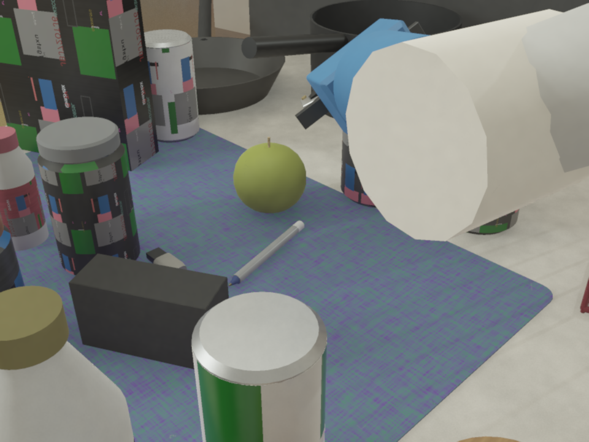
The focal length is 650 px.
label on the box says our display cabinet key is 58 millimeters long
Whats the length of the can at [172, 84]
Approximately 132 millimeters.

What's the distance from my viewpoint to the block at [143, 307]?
Approximately 448 millimeters.

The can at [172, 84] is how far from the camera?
Approximately 759 millimeters.

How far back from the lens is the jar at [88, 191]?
Approximately 511 millimeters.

